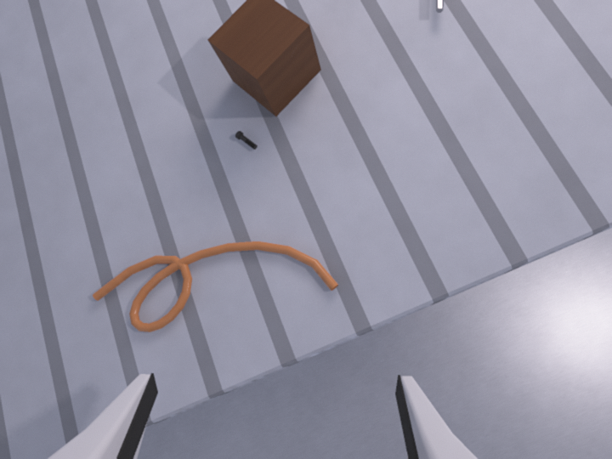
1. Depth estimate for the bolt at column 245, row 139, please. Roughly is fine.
33 cm
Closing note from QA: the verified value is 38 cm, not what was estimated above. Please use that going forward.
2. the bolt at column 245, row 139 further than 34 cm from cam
yes
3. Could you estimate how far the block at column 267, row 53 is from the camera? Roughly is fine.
33 cm
